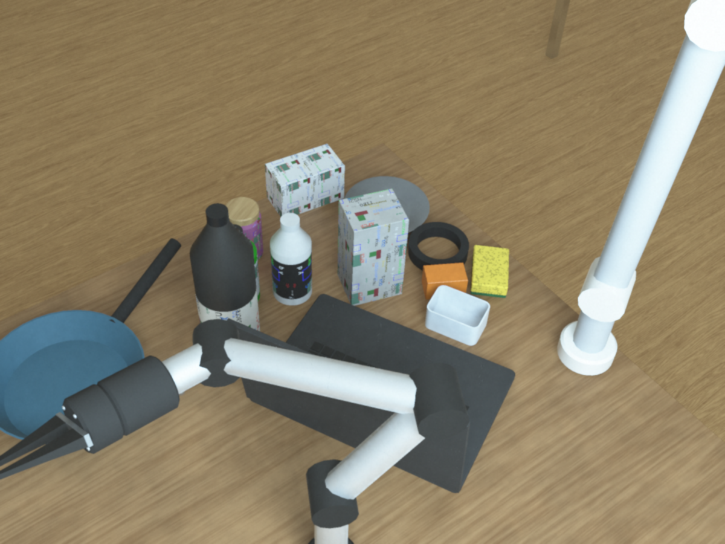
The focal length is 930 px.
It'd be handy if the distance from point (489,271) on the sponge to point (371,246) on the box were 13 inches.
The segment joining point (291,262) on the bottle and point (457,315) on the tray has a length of 11 inches.
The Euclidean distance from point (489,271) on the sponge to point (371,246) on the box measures 9 inches.
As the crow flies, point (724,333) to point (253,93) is 67 inches.
